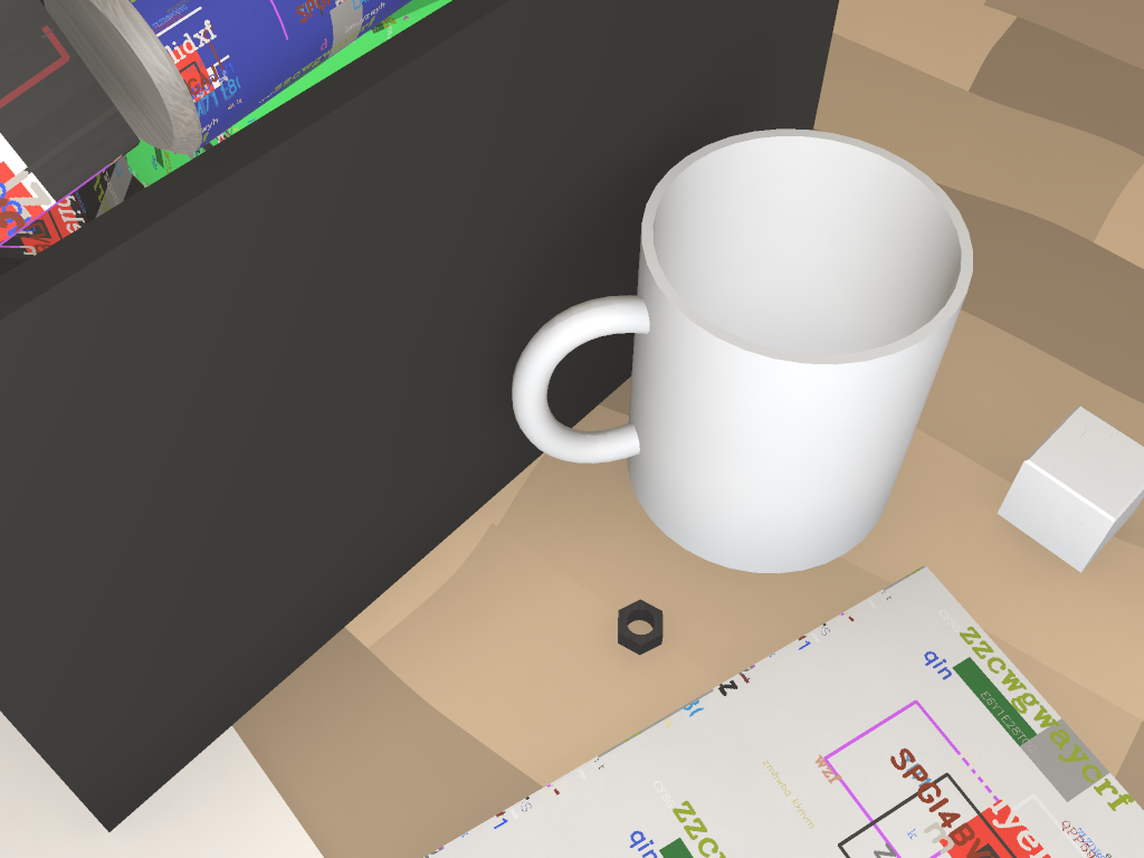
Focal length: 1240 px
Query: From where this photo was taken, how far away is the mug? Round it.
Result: Approx. 39 centimeters.
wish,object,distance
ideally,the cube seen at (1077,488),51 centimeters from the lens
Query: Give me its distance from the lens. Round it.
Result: Approx. 36 centimeters.
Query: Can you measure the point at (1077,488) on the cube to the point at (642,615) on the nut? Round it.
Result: Approx. 13 centimeters.
